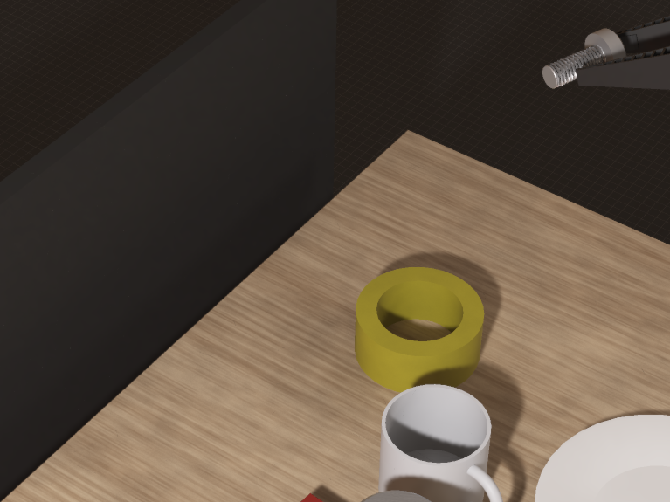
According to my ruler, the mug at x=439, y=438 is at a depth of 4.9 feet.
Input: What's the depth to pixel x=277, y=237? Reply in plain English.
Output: It's 6.3 feet away.
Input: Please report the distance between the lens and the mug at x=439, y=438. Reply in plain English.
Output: The depth is 4.9 feet.
